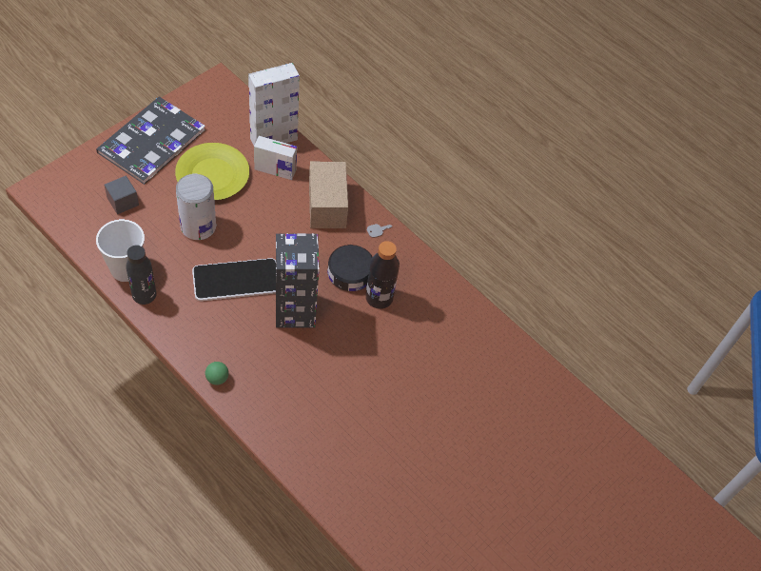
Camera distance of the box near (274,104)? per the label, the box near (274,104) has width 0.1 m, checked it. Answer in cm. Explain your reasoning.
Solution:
Physical size ≈ 10.0 cm (as stated)
Opposite edges: (249, 104), (297, 103)
Size in the image = √((297 - 249)² + (104 - 103)²) = 48 px
Focal length ≈ 1040 px
Depth = focal length × physical size / size in the image = 1040 × 10.0 / 48 = 216.7 cm
